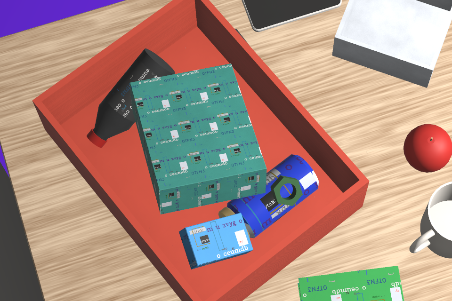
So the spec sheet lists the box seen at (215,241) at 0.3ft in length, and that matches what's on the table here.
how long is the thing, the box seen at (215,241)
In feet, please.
0.3ft
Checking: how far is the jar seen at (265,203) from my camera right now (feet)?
5.8ft
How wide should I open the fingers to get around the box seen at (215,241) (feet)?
0.2ft
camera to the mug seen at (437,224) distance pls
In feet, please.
5.9ft
